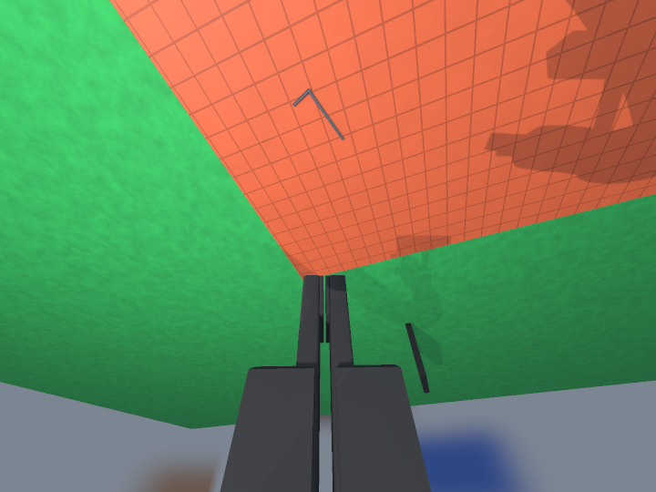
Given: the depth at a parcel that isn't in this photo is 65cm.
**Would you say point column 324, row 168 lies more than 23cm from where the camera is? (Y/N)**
Y

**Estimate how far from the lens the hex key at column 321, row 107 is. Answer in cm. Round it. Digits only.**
30

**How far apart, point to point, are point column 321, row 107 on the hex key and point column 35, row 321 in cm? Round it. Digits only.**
280

